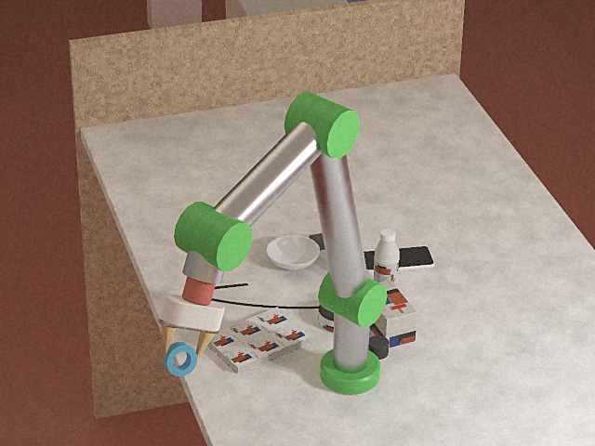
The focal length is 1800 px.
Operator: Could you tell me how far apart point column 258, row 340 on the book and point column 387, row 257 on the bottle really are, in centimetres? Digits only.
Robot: 31
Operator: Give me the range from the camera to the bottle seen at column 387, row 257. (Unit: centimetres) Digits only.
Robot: 356
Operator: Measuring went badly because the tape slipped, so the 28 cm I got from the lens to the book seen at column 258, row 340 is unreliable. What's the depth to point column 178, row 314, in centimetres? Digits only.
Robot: 291
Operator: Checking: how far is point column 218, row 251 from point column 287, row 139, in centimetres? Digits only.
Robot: 24
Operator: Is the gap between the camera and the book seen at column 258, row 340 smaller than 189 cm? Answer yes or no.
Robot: no
